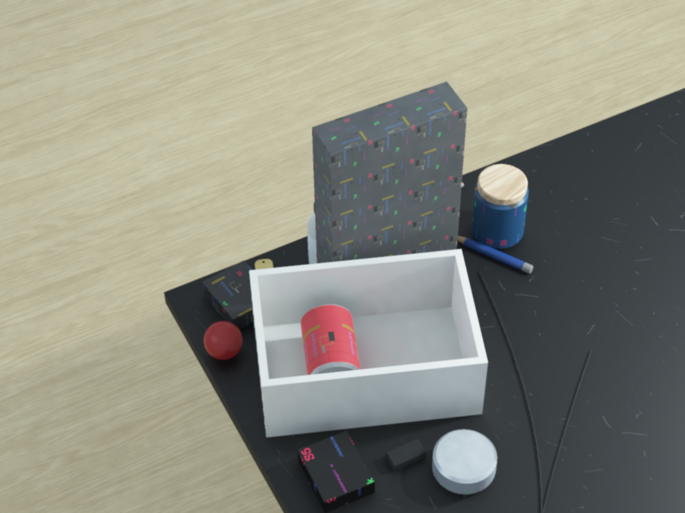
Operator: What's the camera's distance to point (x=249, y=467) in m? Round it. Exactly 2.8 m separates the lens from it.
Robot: 2.8
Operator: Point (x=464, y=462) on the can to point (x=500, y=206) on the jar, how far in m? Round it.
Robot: 0.4
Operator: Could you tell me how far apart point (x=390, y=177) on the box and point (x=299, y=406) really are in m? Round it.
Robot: 0.3
